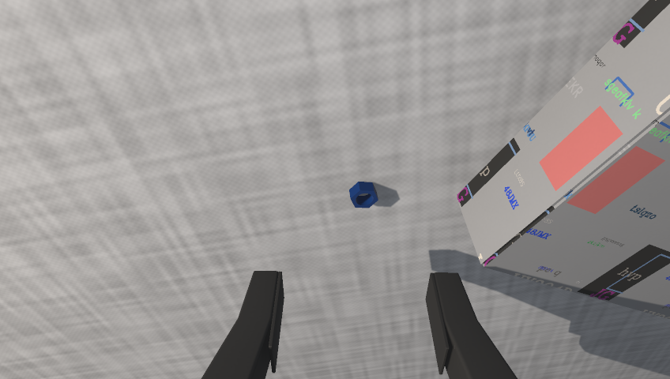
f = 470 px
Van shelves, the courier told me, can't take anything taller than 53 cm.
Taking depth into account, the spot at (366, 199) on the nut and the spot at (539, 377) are 25 cm apart.
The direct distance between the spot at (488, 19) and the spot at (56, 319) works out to 23 cm.
